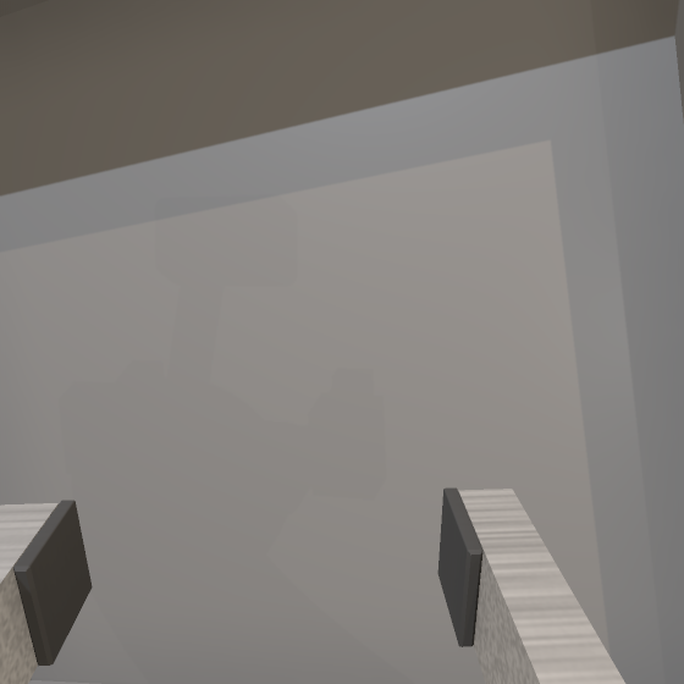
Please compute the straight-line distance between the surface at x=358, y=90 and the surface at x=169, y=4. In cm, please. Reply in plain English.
My estimate is 8.3 cm.

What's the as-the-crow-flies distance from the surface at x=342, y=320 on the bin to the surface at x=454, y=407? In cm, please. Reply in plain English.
roughly 5.1 cm

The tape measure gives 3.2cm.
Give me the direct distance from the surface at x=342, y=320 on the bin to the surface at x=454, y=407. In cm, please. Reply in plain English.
Straight line: 3.2 cm.

